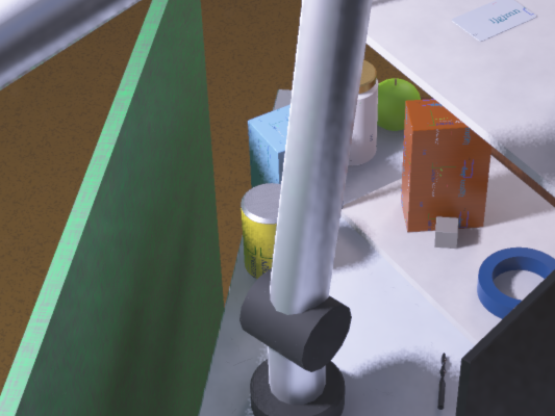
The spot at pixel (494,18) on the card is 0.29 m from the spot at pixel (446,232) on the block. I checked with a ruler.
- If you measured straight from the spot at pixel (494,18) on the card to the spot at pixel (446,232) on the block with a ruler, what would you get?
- 0.29 m
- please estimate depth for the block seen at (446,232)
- 1.72 m
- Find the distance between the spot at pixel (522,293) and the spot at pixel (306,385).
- 0.33 m
